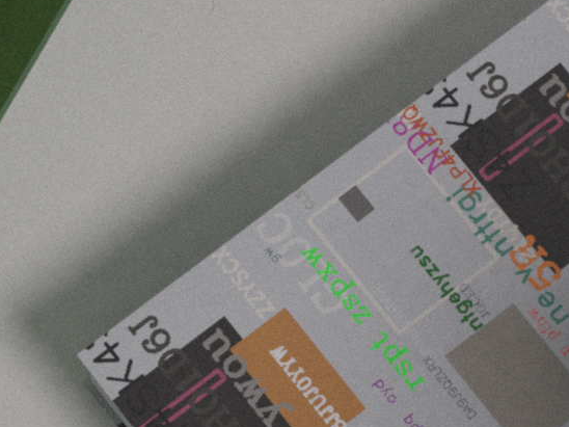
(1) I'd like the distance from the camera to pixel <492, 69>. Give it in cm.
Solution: The depth is 93.3 centimeters.
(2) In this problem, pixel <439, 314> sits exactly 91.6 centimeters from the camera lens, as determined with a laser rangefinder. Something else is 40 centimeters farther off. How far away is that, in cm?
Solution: It works out to 131.6 centimeters.
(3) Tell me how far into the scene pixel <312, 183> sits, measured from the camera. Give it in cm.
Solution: 92.5 centimeters.
